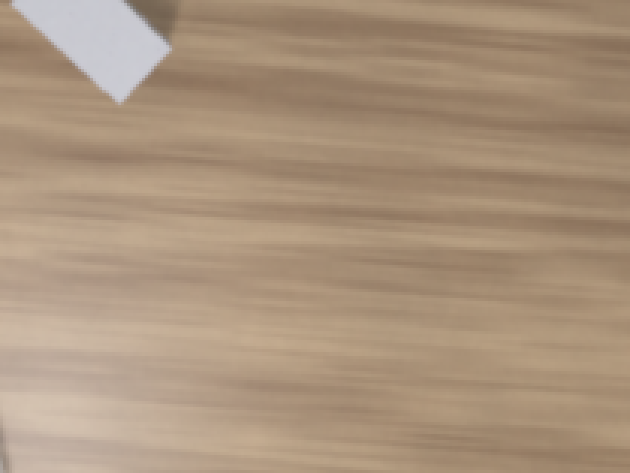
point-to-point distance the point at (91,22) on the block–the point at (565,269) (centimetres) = 16.8
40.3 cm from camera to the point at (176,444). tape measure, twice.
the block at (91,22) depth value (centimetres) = 34.6
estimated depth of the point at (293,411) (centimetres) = 40.5
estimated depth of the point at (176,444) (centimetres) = 40.3
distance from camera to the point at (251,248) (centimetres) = 38.8
